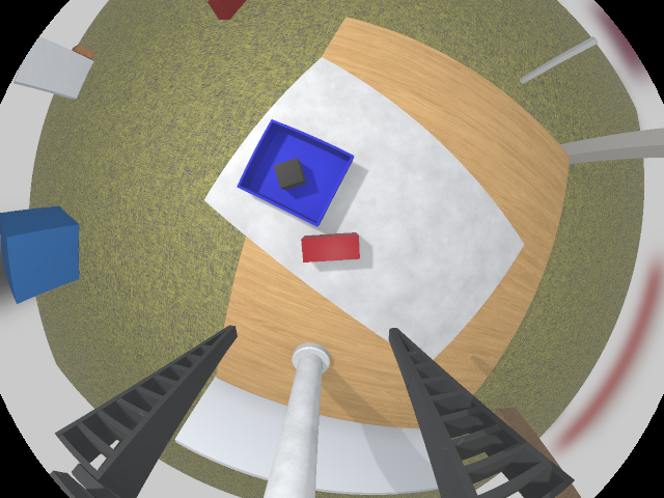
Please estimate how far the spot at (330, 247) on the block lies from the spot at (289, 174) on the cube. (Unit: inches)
About 5.9 inches apart.
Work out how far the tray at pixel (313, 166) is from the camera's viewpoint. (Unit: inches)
About 16.6 inches.
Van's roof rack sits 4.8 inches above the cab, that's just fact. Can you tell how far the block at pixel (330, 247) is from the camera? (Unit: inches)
Its depth is about 15.8 inches.
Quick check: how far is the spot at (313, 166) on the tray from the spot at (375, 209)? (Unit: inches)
roughly 5.8 inches
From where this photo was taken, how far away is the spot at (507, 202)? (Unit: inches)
Estimated at 16.9 inches.
